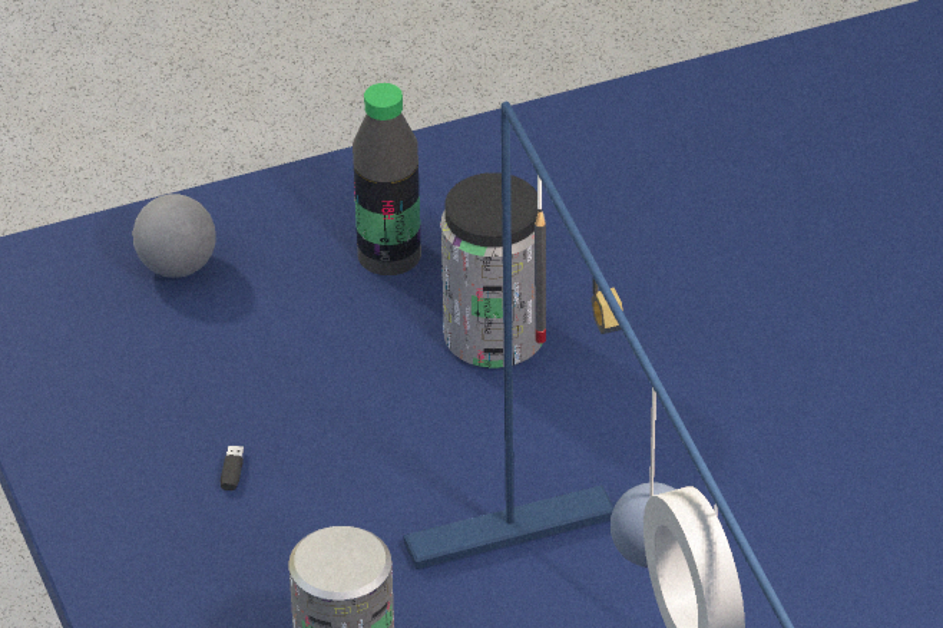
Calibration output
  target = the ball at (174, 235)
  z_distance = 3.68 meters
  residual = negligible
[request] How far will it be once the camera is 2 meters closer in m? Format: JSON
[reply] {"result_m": 1.68}
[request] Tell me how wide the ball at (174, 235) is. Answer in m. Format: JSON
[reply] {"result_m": 0.07}
